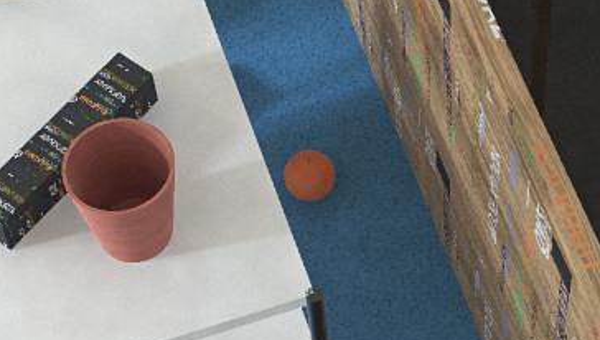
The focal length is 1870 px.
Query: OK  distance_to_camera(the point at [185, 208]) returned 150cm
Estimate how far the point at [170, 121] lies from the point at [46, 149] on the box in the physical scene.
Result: ~11cm
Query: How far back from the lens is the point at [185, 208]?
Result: 150cm
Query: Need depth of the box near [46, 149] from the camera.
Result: ~149cm
